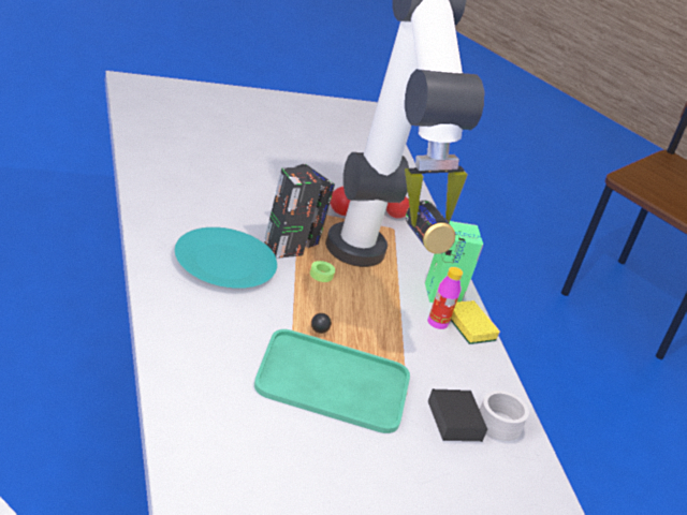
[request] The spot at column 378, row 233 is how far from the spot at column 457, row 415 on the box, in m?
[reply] 0.57
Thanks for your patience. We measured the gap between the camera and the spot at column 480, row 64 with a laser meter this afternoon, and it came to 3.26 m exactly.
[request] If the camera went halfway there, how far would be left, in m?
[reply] 1.63
